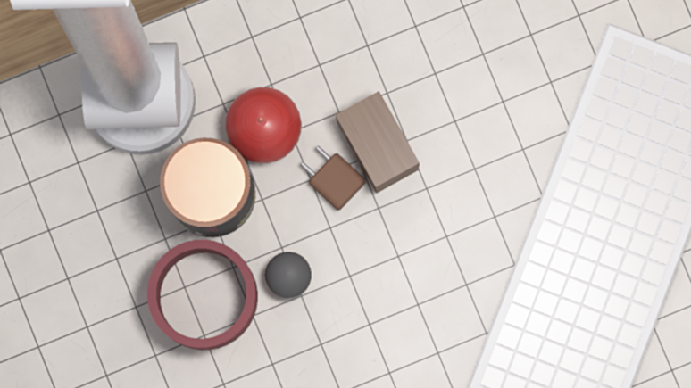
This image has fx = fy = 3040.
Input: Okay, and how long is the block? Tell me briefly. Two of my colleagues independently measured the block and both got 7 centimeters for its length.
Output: 7 centimeters.
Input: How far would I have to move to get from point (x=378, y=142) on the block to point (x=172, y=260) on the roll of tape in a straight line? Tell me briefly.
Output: It comes to 19 centimeters.
